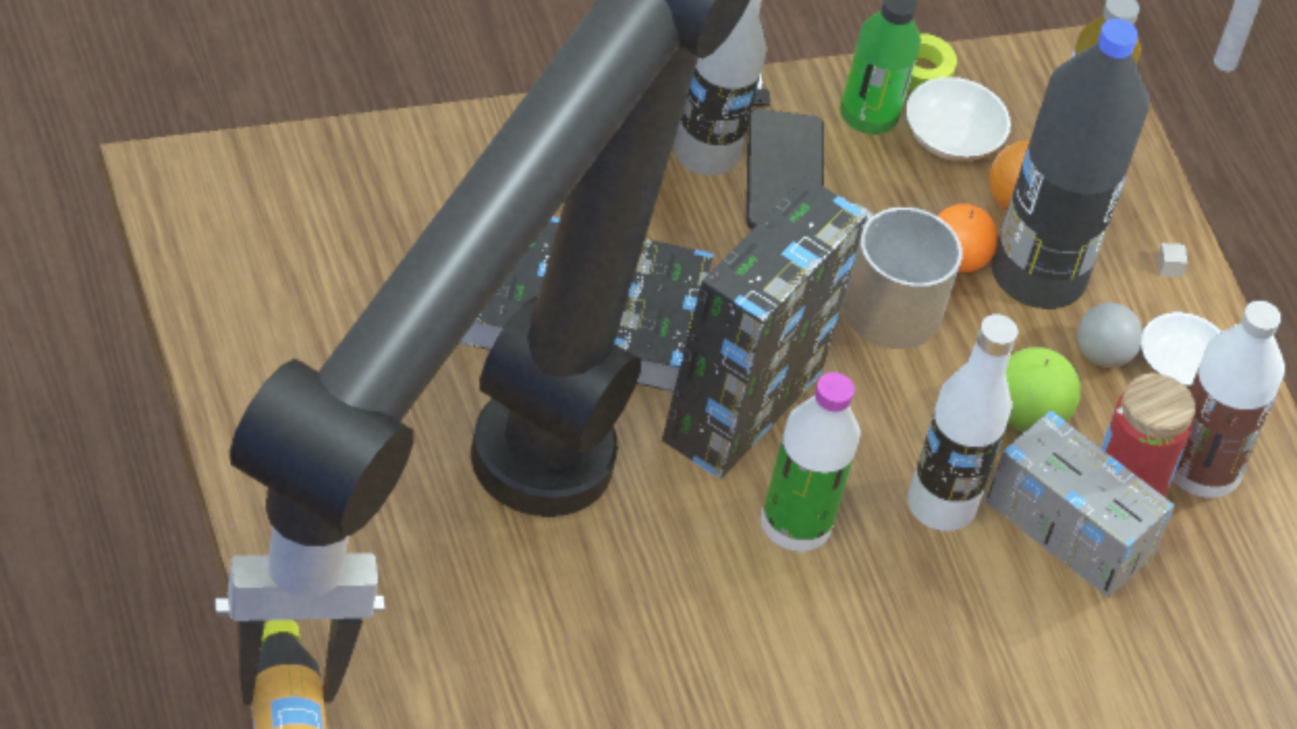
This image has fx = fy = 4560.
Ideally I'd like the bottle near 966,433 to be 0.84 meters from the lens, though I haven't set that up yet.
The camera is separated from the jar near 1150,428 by 3.78 meters.
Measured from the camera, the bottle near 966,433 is 3.73 meters away.
